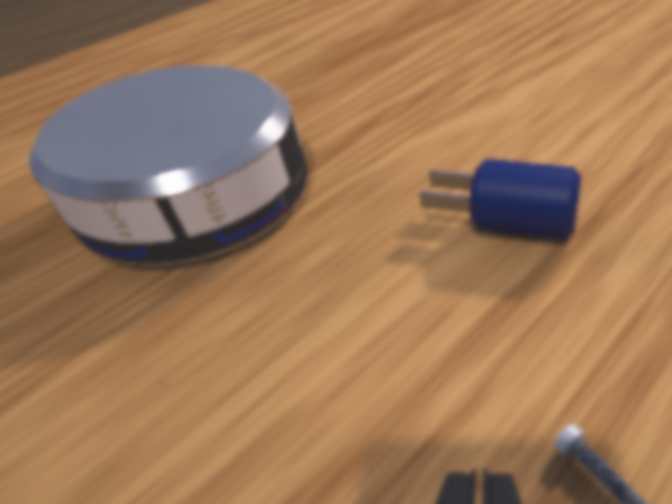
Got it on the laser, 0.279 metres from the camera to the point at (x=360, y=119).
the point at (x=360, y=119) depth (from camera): 0.279 metres
